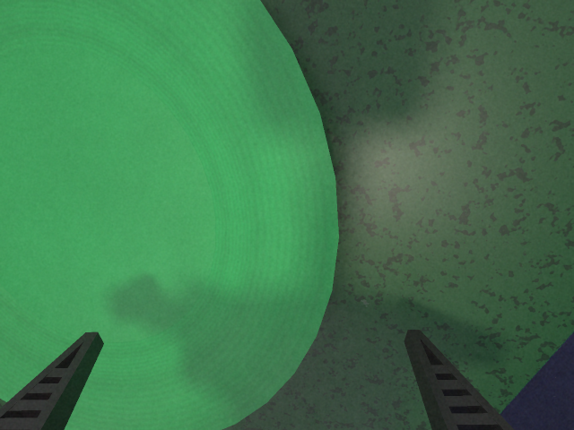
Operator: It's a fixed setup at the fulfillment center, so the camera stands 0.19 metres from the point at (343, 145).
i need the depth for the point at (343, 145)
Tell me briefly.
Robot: Depth: 0.19 metres.
